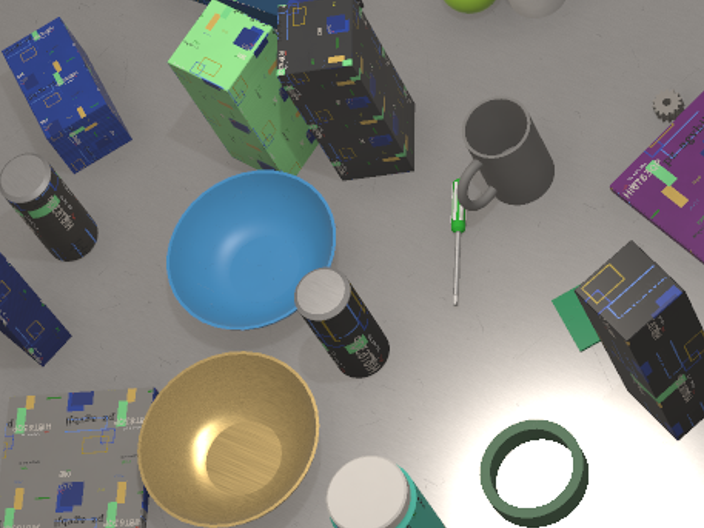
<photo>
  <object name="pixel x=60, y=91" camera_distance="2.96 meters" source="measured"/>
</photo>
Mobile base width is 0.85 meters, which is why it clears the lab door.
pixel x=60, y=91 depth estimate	2.96 meters
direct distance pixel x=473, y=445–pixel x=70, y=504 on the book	0.36 meters
